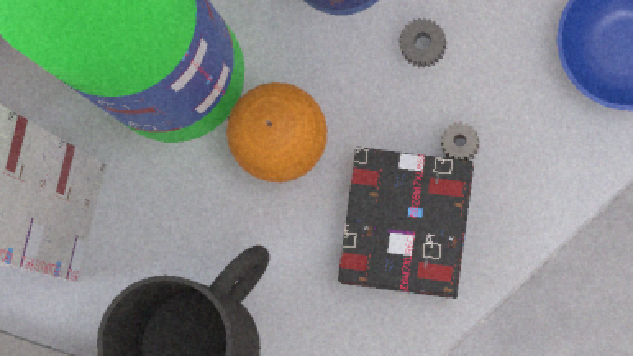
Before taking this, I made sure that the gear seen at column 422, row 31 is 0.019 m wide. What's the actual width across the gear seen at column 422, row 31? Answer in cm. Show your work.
Actual size = 1.9 cm (your figure)
So the width is 1.9 cm.
